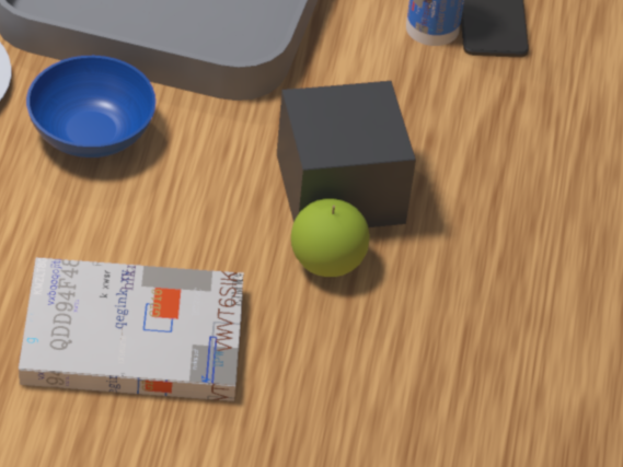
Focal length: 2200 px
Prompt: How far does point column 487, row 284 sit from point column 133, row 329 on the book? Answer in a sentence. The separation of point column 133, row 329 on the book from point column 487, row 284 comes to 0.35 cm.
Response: About 0.35m, going by the photo. Is 0.35 cm a typo?

